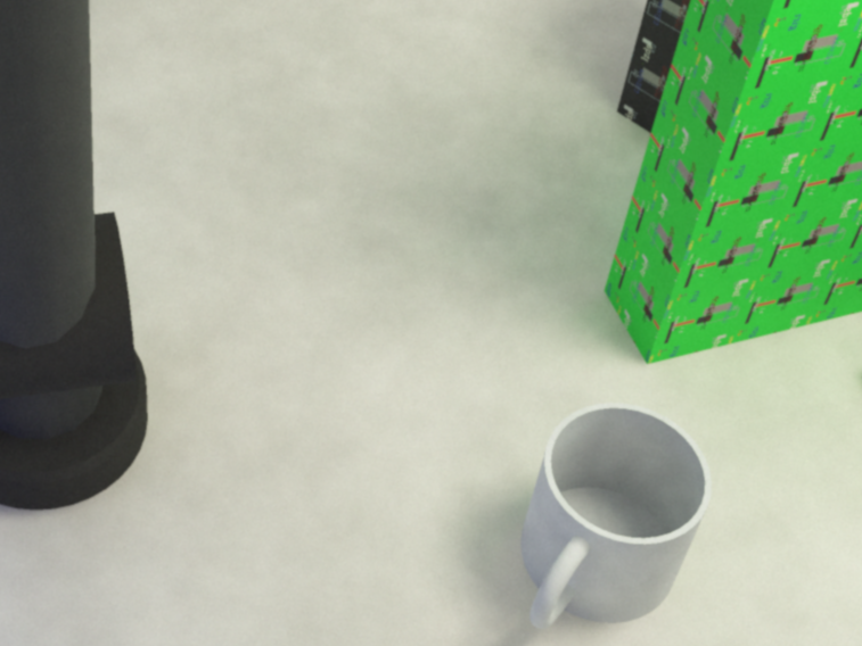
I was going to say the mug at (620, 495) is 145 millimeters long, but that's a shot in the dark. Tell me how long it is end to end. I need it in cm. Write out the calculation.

Distance from the camera ≈ 83.6 cm
Opposite edges: (585, 619), (646, 409)
Span in pixels = √((646 − 585)² + (619 − 409)²) = 219 px
Focal length ≈ 1640 px
Actual span = distance from the camera × span in pixels / focal length = 83.6 × 219 / 1640 = 11.2 cm
